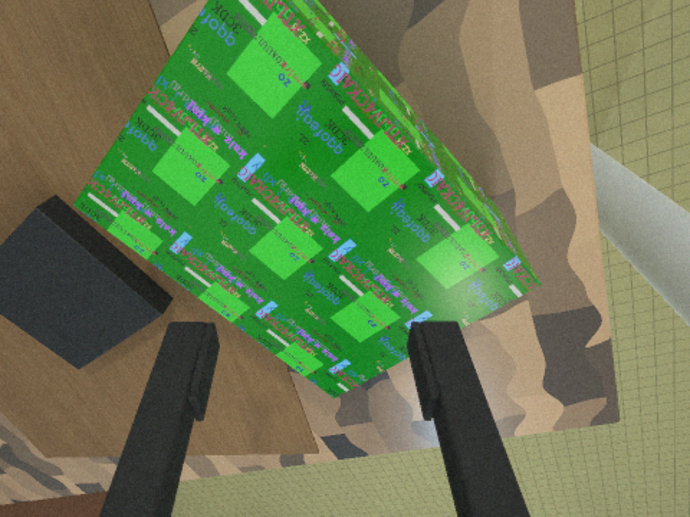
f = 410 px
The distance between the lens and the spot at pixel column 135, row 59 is 225 mm.
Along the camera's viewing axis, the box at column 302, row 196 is 177 mm out.
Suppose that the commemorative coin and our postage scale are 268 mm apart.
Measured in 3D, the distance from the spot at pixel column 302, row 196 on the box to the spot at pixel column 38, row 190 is 225 mm.
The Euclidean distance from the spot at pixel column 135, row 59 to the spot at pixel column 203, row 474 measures 458 mm.
